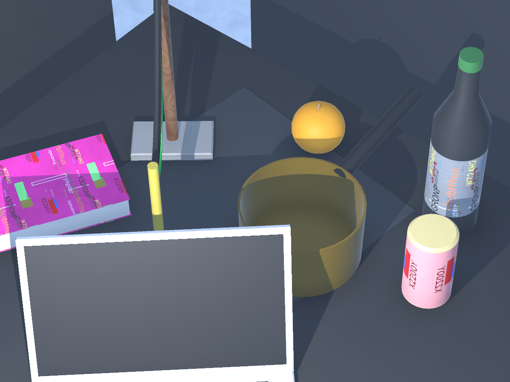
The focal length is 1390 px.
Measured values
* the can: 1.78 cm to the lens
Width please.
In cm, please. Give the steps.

1.78 cm can't be right, so I'll go by the picture.
Distance from the camera ≈ 178.4 cm
Opposite edges: (404, 258), (454, 264)
Size in pixels = √((454 − 404)² + (264 − 258)²) = 50 px
Real size = distance from the camera × size in pixels ÷ focal length = 178.4 × 50 ÷ 1390 = 6.4 cm
